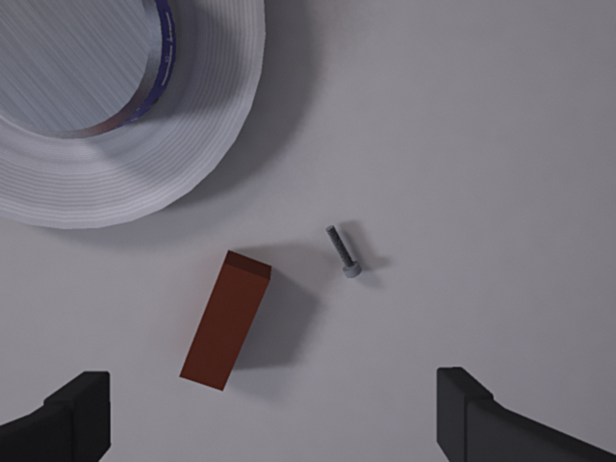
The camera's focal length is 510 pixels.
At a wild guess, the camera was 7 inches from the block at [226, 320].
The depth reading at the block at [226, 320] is 10 inches.
